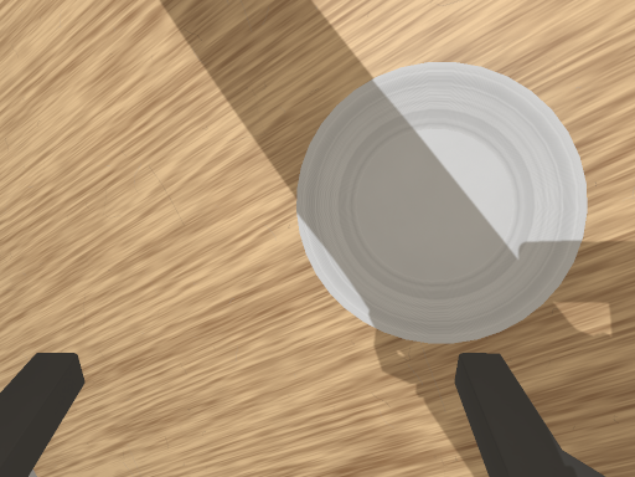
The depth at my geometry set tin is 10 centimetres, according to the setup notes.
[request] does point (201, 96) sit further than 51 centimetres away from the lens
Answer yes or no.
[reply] No.
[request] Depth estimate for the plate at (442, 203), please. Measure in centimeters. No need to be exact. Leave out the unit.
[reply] 34
